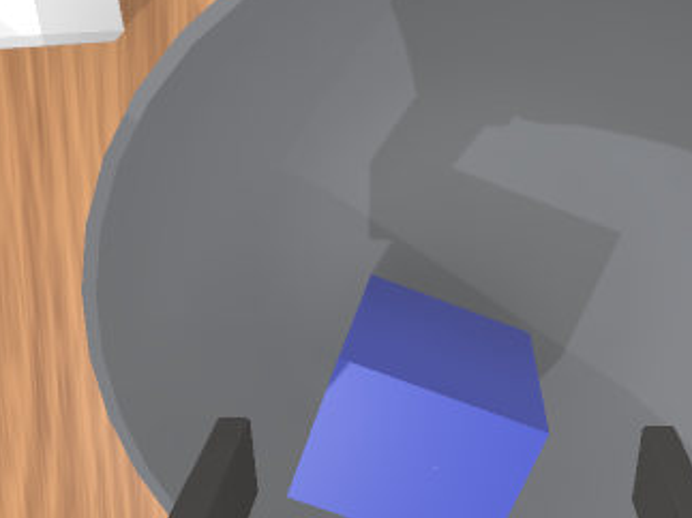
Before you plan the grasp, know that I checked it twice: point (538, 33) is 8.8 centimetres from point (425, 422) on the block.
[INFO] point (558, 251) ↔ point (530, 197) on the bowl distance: 1.6 centimetres.
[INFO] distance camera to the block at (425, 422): 14.5 centimetres.
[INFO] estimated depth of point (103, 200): 15.8 centimetres.
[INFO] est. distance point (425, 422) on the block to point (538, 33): 8.8 centimetres.
